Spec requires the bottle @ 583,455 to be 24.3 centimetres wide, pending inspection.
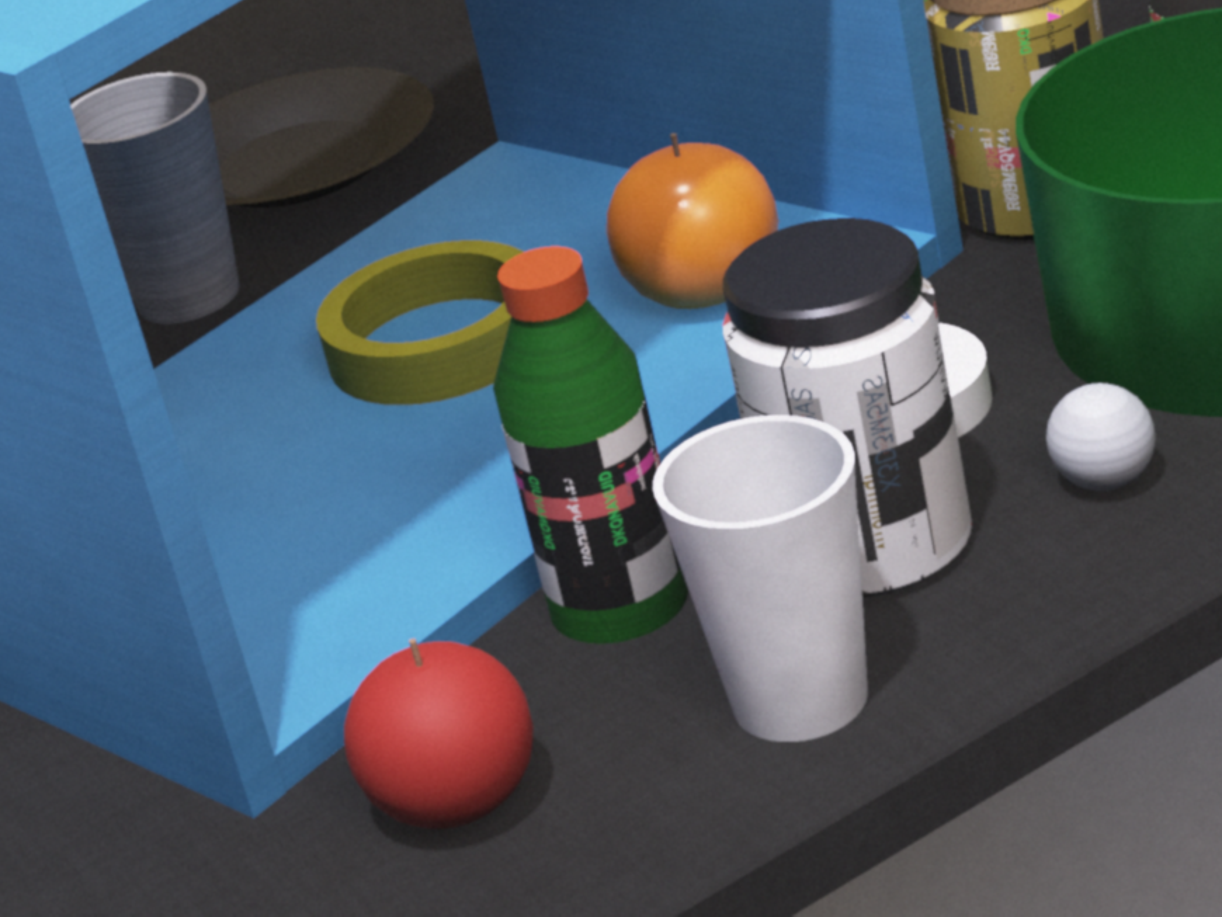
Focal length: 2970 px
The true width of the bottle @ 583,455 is 5.2 centimetres.
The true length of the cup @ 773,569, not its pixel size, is 11 centimetres.
